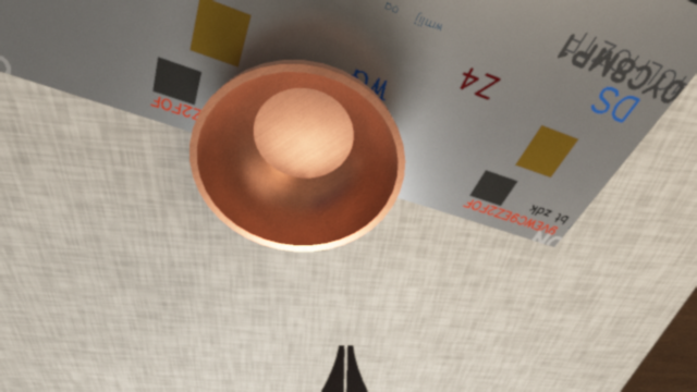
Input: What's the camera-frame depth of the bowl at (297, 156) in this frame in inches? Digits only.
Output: 9
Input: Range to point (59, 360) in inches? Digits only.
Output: 12.8
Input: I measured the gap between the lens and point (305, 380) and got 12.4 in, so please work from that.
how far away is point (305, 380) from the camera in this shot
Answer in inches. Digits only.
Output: 12.4
